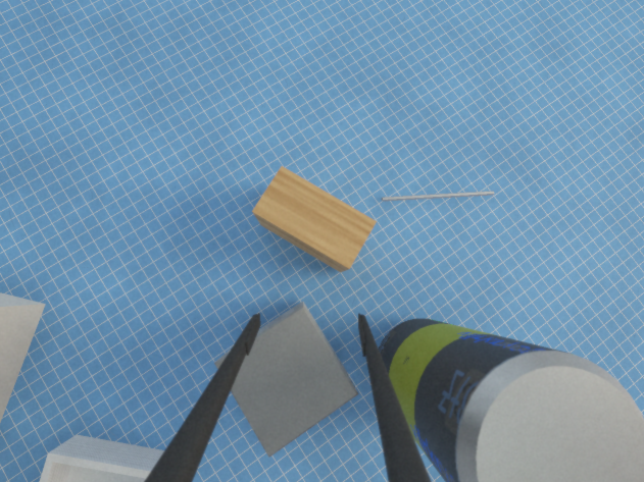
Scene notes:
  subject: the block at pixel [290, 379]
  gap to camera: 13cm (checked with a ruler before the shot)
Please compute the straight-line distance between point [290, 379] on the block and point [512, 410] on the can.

approximately 8cm

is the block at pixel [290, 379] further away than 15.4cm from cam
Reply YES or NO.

NO

